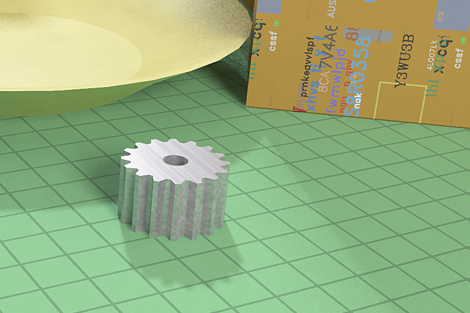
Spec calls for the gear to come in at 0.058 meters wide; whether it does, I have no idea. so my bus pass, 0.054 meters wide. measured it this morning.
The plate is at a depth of 0.443 meters.
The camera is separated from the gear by 0.282 meters.
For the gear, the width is 0.03 meters.
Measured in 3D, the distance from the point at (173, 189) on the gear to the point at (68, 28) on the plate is 0.177 meters.
